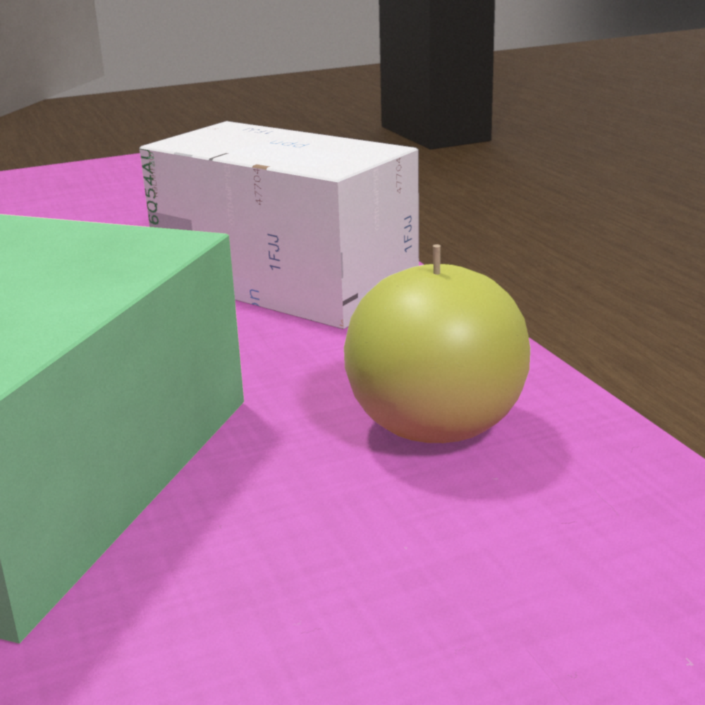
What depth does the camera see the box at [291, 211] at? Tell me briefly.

Roughly 453 mm from the viewpoint.

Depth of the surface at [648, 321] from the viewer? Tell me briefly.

About 2138 mm from the camera.

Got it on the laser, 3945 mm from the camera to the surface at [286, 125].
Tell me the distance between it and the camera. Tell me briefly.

3945 mm.

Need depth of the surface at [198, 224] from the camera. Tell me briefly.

493 mm.

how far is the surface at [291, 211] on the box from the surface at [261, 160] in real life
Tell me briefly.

32 mm

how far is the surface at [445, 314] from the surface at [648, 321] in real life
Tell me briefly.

Straight line: 1904 mm.

